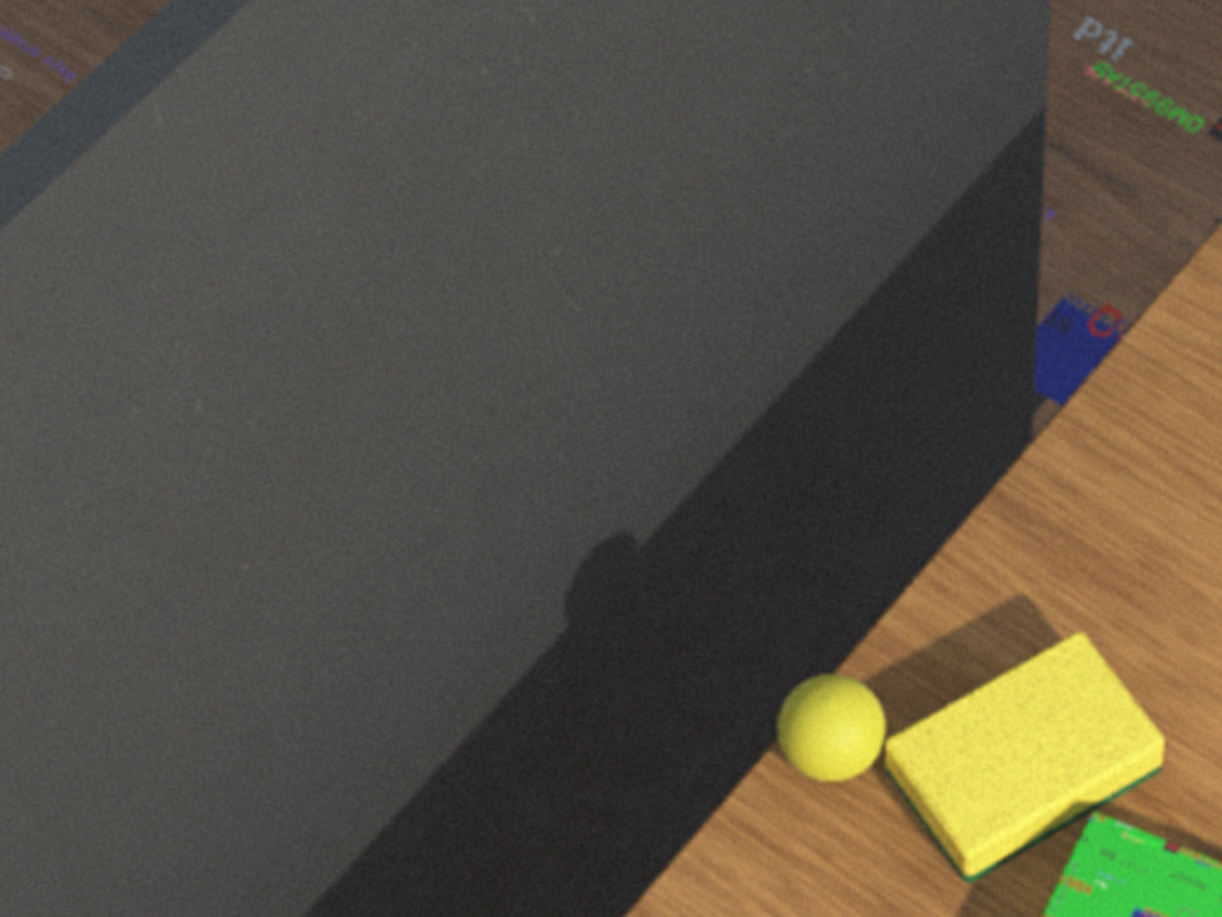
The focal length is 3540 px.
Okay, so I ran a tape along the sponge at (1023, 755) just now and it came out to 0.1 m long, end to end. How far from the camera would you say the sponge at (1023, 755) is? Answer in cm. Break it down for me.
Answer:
Real span = 10.0 cm (from the question)
Edge pixels: (918, 817), (1129, 693)
Span in the image = √((1129 − 918)² + (817 − 693)²) = 245 px
Depth = focal length × real span ÷ span in the image = 3540 × 10.0 ÷ 245 = 144.5 cm
